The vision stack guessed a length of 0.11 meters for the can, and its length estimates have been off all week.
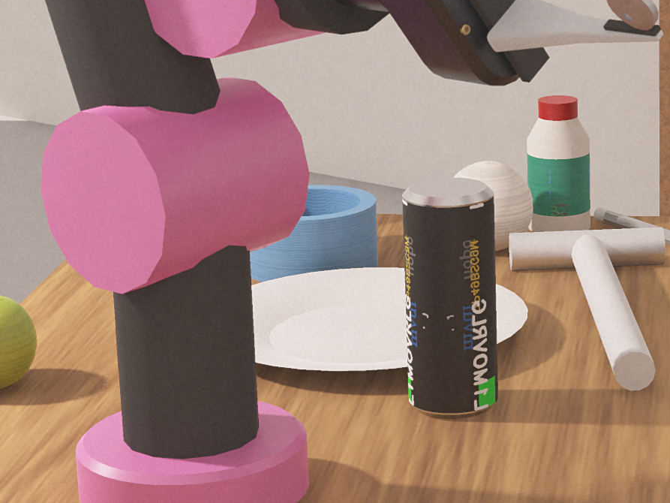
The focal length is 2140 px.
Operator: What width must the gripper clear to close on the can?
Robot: roughly 0.05 meters
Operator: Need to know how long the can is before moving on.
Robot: roughly 0.14 meters
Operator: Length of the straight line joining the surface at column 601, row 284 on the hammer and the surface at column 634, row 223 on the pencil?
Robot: roughly 0.21 meters
